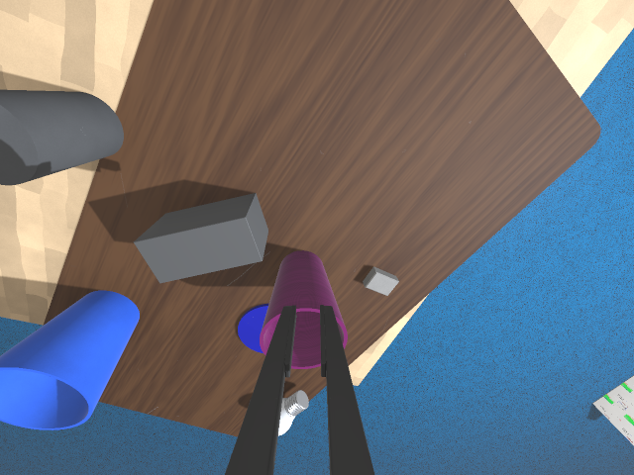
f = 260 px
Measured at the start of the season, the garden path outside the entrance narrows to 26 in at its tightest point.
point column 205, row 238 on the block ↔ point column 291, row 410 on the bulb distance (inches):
11.7
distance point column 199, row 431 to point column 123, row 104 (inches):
88.1
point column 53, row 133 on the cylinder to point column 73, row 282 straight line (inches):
7.9
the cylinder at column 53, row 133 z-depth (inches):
6.1
